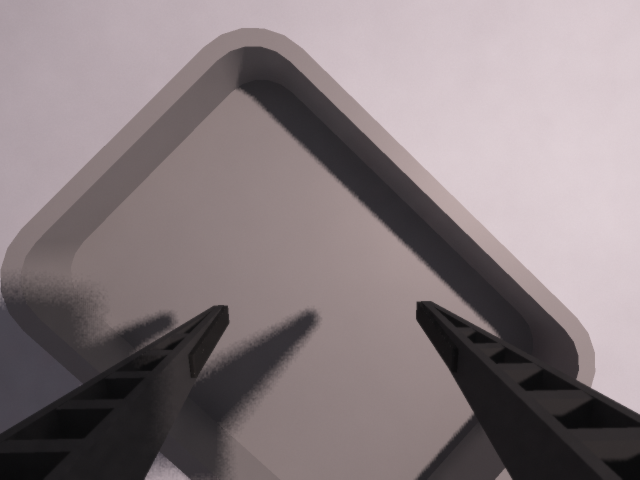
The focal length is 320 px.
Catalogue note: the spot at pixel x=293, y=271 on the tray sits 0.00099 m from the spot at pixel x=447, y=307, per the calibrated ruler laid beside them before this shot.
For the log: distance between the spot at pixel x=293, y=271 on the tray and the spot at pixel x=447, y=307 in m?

I think there's been a mix-up: it looks like 0.08 m, not 0.00099 m.

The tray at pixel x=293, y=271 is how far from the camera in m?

0.16 m.

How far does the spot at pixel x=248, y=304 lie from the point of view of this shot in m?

0.16 m.

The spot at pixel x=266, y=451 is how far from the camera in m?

0.16 m.

